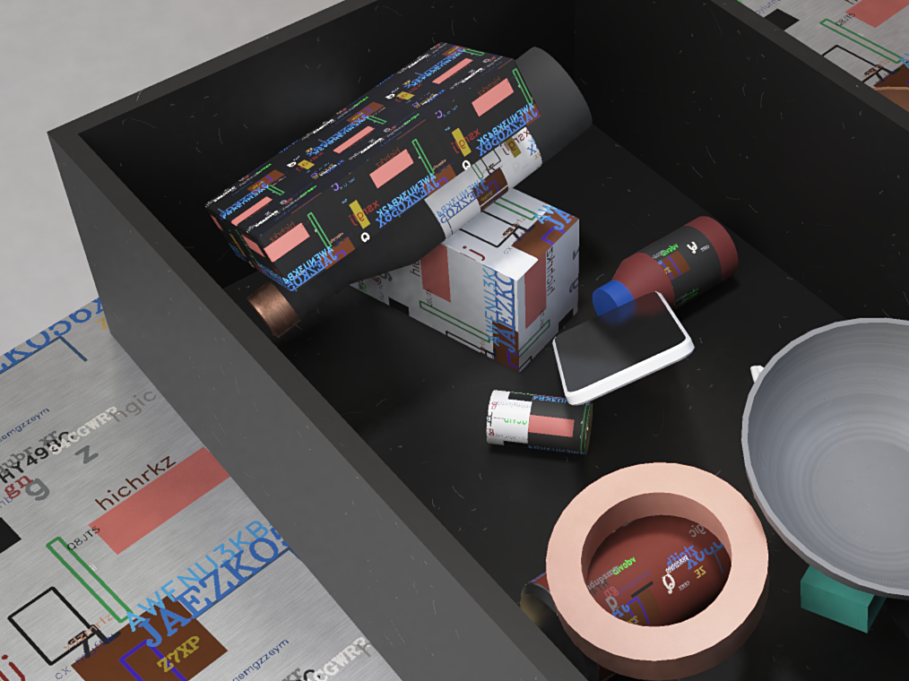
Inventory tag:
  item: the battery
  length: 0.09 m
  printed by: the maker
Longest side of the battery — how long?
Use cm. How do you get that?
Real span ≈ 9.0 cm, as given
So the length is 9.0 cm.
